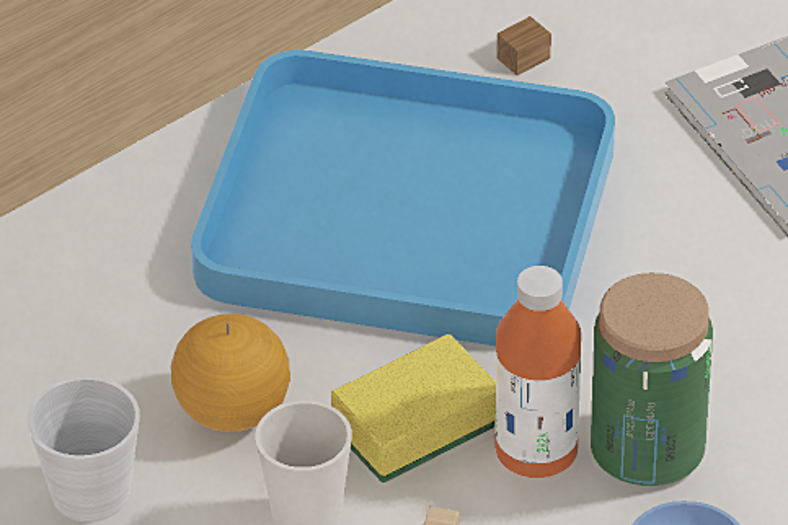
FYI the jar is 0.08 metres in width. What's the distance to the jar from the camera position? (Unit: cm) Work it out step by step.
Physical size ~ 8.0 cm (as stated)
Endpoints: (592, 376), (708, 381)
Size in pixels = sqrt((708 - 592)**2 + (381 - 376)**2) = 116 px
Focal length ~ 4110 px
Depth = focal length * physical size / size in pixels = 4110 * 8.0 / 116 = 283.4 cm
